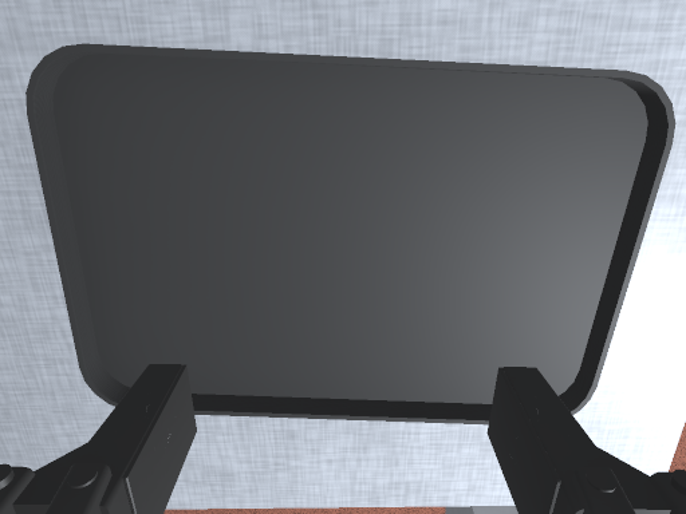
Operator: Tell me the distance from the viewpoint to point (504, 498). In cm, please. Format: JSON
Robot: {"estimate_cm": 28}
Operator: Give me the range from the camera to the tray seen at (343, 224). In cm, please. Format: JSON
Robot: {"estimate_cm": 21}
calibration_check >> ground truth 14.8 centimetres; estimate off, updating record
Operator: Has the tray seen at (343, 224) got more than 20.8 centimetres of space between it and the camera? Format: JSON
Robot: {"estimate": false}
